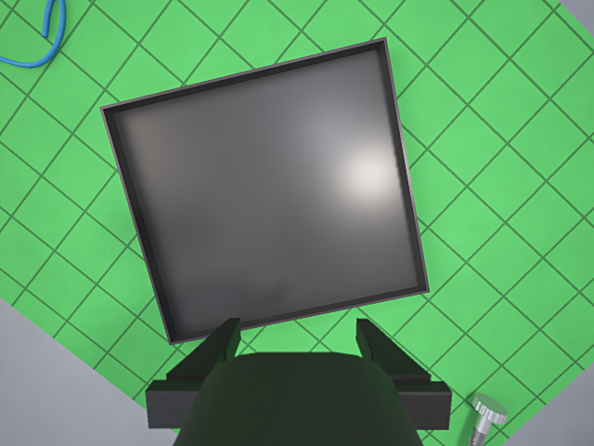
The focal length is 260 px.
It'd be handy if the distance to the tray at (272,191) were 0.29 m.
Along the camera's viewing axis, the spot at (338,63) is 0.245 m out.
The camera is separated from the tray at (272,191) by 0.26 m.
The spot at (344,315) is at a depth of 0.277 m.
